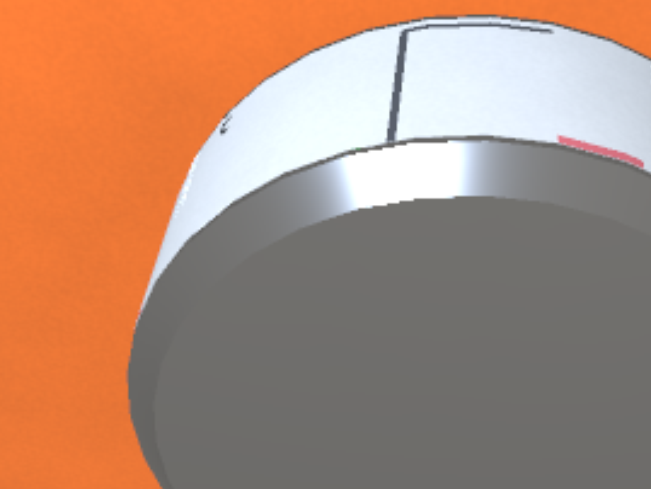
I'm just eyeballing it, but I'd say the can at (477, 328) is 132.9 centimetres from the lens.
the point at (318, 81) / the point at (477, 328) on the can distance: 3.4 centimetres
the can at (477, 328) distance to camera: 14.2 centimetres
